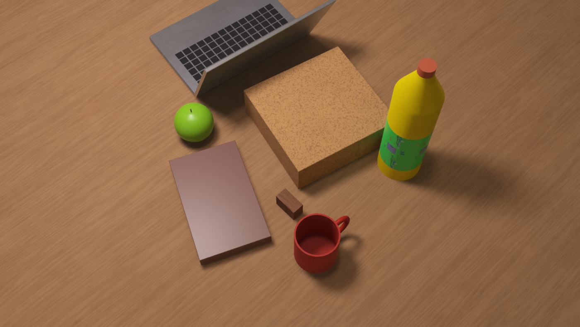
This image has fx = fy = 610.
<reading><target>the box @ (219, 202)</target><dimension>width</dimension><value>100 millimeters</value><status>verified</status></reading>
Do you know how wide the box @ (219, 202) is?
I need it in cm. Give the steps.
Real span ≈ 10.0 cm (from the question)
Answer: 10.0 cm
